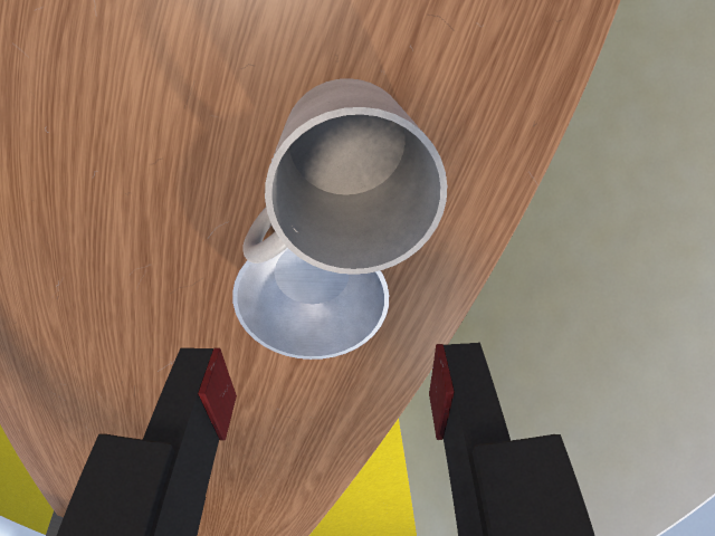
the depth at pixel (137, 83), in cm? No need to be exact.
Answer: It's about 21 cm away.
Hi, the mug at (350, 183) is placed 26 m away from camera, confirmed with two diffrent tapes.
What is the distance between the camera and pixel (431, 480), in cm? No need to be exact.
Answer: Looks like 95 cm.
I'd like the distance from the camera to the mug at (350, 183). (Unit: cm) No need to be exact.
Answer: I think there's been a mix-up: it looks like 26 cm, not 26 m.
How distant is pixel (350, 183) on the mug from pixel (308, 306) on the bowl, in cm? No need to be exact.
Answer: My estimate is 10 cm.
